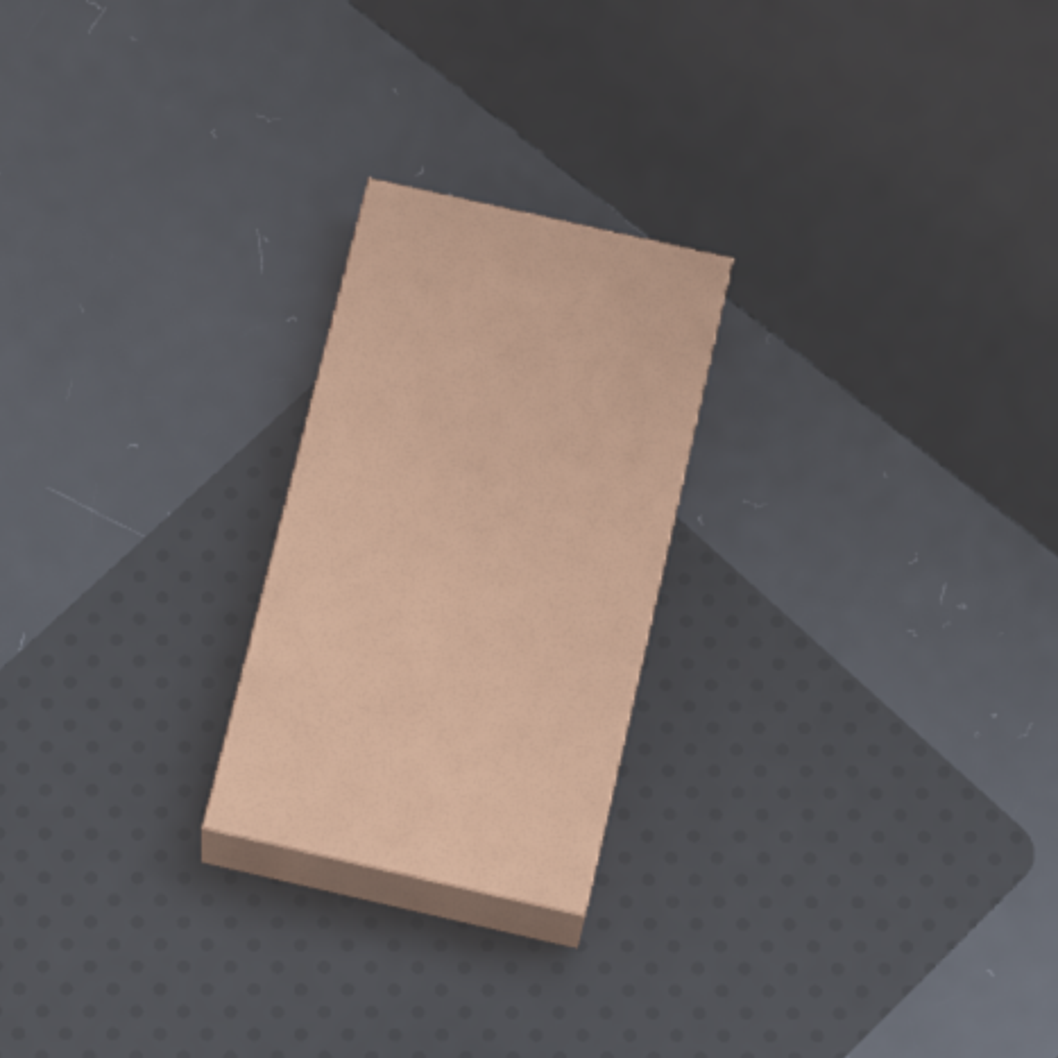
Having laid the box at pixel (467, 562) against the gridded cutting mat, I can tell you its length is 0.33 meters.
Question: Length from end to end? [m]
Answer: 0.33 meters

